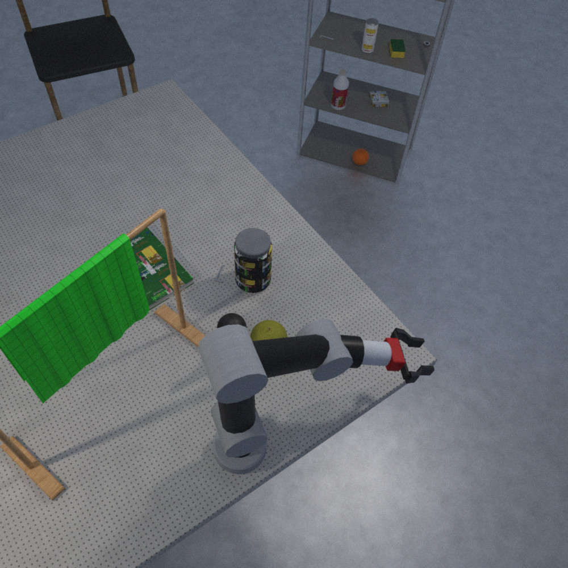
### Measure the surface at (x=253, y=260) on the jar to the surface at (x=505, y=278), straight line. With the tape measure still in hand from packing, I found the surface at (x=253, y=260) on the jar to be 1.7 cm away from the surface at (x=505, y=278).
That 1.7 cm doesn't fit this picture. I'd estimate 1.69 m.

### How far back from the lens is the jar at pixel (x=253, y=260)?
Estimated at 1.29 m.

